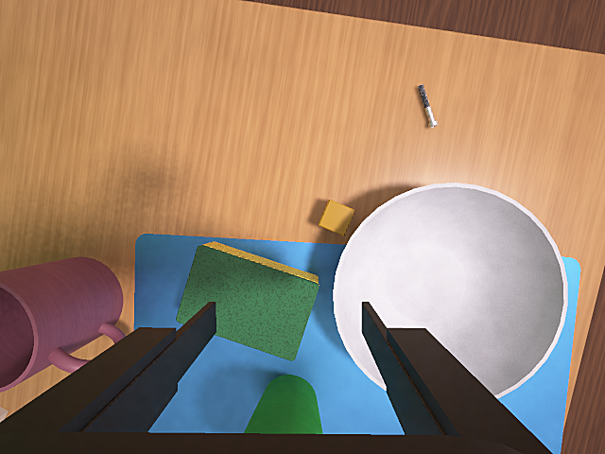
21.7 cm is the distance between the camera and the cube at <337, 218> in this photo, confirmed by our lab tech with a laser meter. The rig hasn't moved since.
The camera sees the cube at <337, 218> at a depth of 21.7 cm.
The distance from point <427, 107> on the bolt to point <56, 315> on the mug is 30.6 cm.
